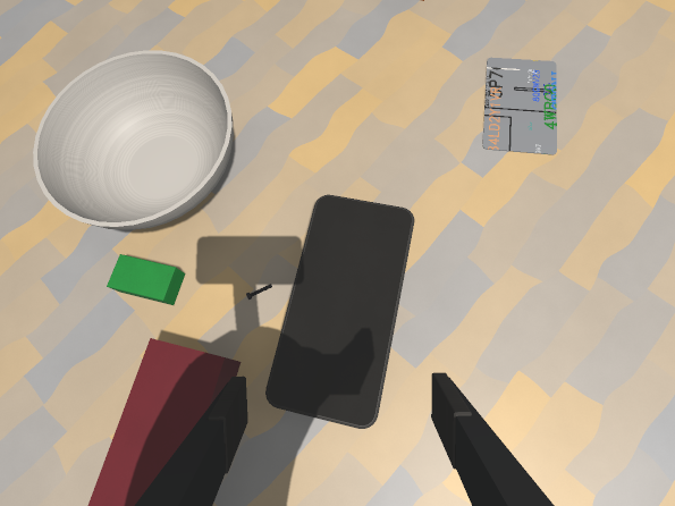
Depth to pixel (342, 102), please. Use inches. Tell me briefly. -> Close to 14 inches.
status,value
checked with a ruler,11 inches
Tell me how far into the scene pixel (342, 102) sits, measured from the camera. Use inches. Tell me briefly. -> The stated value is 11 inches.
